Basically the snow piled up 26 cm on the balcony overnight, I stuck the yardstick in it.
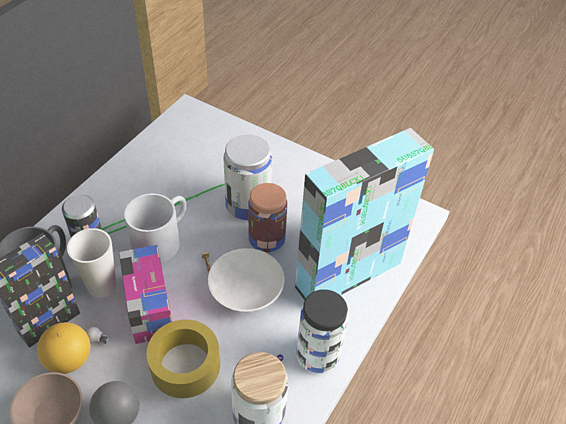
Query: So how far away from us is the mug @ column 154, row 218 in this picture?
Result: Its depth is about 118 cm.
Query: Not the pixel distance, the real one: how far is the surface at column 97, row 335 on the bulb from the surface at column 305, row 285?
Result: approx 34 cm
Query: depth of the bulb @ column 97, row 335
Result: 103 cm from the camera.
